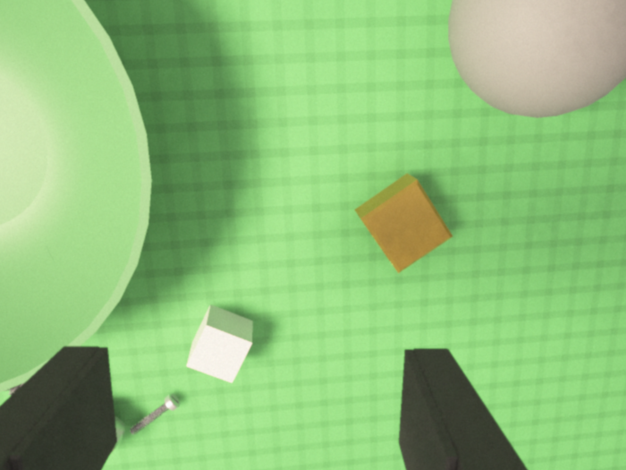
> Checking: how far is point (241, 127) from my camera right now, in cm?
Around 21.1 cm.
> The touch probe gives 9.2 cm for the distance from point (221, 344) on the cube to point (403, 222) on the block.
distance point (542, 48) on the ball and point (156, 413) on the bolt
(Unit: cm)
Around 21.7 cm.
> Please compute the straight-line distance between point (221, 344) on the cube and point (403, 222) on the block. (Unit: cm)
9.2 cm.
